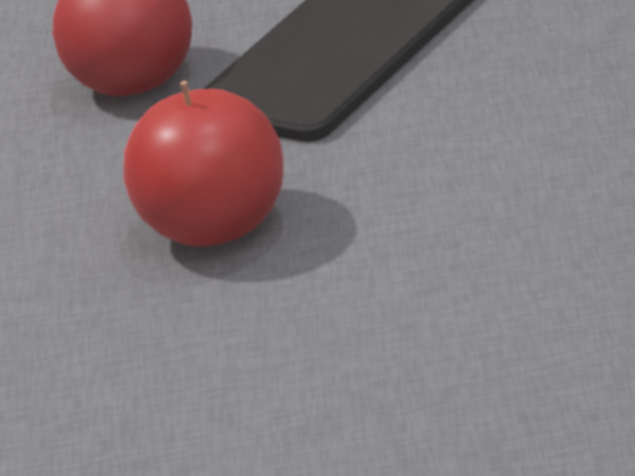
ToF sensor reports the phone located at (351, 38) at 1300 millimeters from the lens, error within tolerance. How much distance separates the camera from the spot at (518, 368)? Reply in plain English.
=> The spot at (518, 368) has a depth from the camera of 1094 millimeters.
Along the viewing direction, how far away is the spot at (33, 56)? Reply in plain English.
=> The distance from the camera to the spot at (33, 56) is 1354 millimeters.
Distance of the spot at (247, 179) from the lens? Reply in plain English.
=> Along the camera's viewing axis, the spot at (247, 179) is 1167 millimeters out.
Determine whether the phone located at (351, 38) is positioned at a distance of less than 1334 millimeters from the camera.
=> yes
